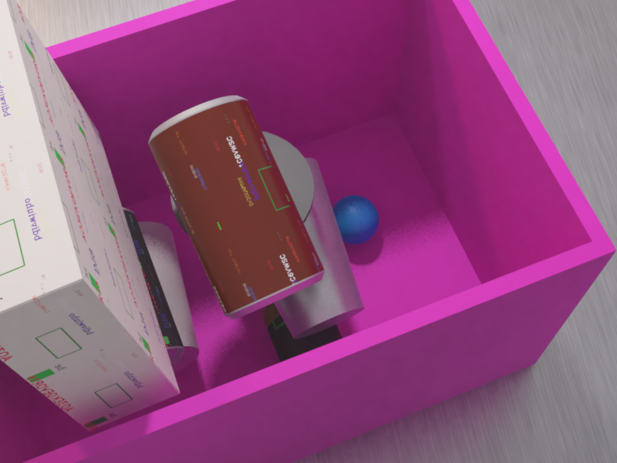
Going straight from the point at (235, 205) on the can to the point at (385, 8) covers 0.234 m.
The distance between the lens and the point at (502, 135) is 0.625 m.
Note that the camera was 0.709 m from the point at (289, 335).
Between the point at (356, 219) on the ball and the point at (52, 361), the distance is 0.337 m.
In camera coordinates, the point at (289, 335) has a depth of 0.709 m.
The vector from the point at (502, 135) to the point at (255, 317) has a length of 0.255 m.
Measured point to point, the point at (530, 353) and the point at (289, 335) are 0.179 m apart.
